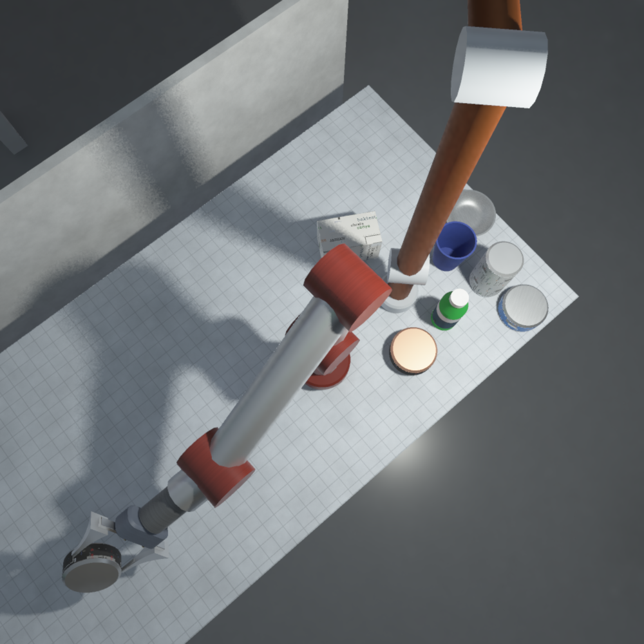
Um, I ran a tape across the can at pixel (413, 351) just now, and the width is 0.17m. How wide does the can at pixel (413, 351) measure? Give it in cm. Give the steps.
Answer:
Actual size = 17.0 cm (your figure)
No estimate is needed, so the answer is 17.0 cm.
